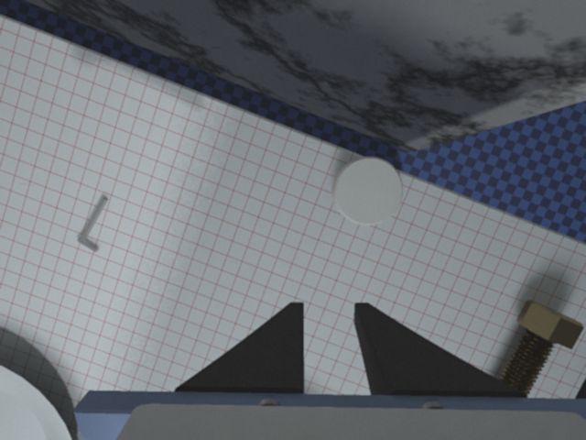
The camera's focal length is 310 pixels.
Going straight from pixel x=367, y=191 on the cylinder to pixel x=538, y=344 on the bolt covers 0.167 meters.
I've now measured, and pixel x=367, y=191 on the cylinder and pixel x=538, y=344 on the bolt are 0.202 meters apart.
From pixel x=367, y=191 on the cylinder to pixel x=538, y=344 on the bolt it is 0.202 meters.
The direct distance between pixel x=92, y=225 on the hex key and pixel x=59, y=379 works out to 0.162 meters.
